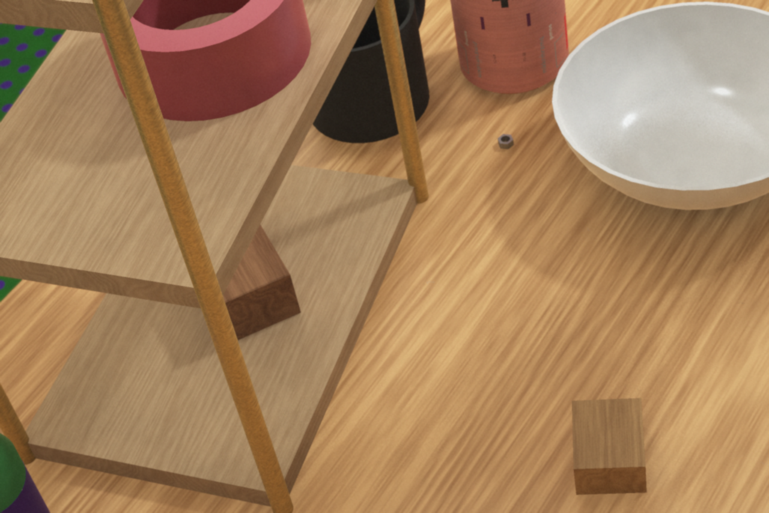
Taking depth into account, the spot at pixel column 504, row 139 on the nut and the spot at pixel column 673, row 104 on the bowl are 12 cm apart.
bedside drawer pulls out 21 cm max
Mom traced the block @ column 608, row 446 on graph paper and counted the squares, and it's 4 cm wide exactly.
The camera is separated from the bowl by 110 cm.
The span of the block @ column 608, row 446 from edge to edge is 4 cm.
